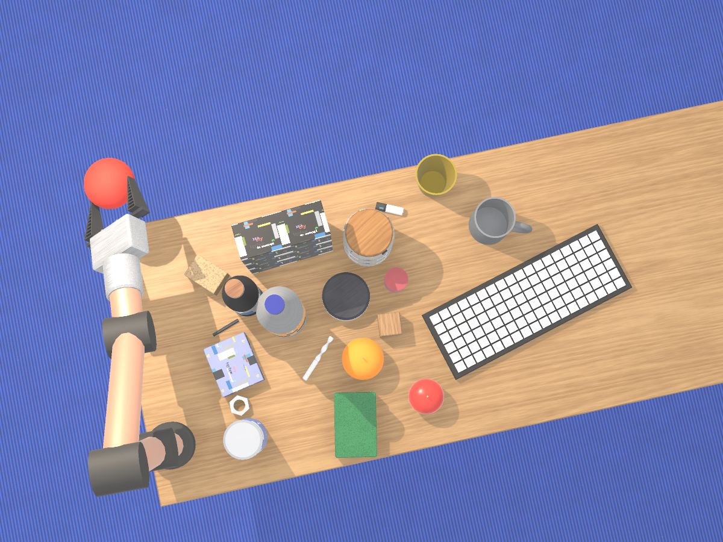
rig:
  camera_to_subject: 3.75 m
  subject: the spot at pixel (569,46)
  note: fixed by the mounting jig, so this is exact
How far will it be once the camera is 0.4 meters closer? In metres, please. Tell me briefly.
Going by the figure you gave, it's 3.35 meters.
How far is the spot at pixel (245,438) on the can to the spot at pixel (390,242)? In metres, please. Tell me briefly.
0.51 meters
